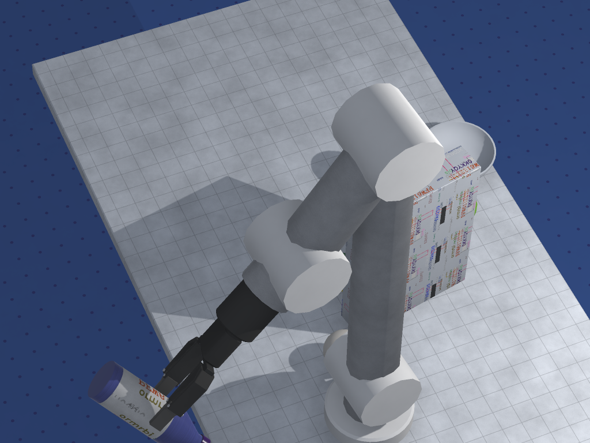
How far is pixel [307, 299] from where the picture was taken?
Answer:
approx. 9.5 ft
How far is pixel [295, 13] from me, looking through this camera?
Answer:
approx. 12.6 ft
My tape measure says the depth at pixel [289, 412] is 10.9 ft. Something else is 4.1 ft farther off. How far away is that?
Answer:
15 ft
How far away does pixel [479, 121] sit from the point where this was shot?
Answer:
approx. 15.3 ft
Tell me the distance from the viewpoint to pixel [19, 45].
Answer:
approx. 15.7 ft
